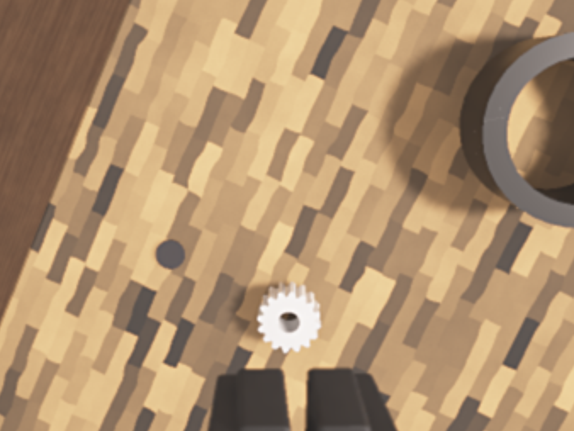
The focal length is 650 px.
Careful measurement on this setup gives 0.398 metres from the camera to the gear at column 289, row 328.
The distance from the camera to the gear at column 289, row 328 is 0.398 metres.
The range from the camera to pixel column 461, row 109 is 0.38 metres.
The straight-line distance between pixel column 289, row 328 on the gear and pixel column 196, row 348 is 0.063 metres.
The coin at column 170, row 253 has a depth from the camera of 0.399 metres.
